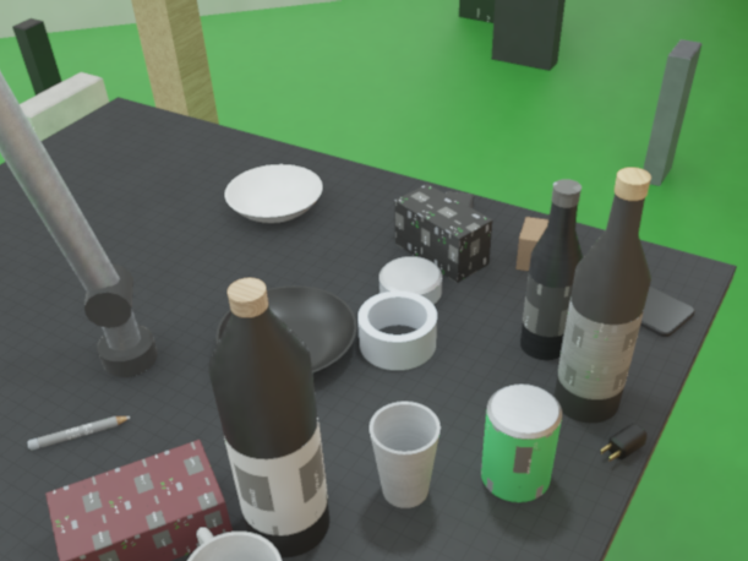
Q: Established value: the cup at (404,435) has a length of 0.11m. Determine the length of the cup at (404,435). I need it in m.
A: 0.11m
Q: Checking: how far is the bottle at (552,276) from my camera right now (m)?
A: approximately 0.904m
